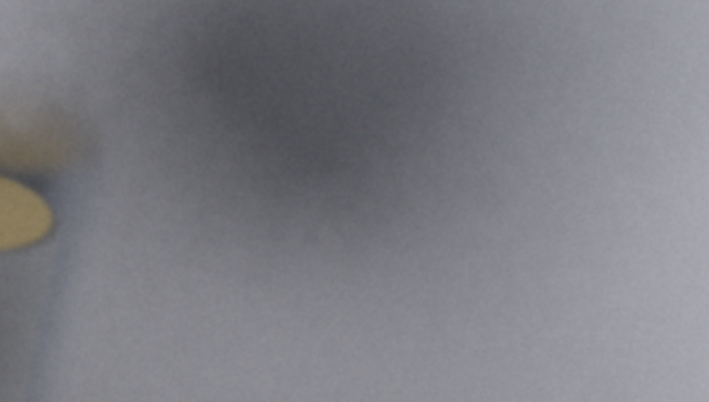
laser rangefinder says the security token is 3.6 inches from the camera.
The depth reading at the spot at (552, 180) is 4.9 inches.
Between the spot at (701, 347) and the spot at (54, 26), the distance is 2.7 inches.
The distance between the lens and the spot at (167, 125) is 4.7 inches.
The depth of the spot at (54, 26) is 4.6 inches.
